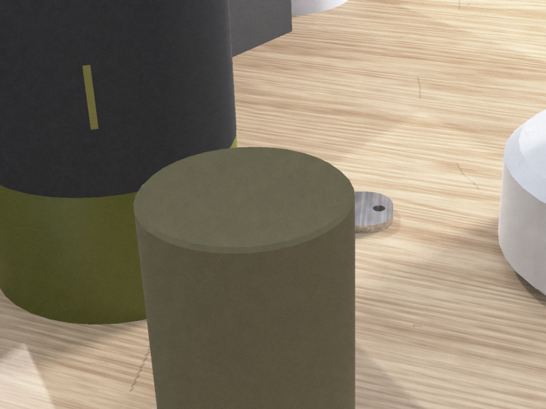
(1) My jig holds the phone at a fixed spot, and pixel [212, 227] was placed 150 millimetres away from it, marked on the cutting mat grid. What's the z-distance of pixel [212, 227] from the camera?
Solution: 150 millimetres
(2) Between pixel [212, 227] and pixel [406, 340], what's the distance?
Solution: 114 millimetres
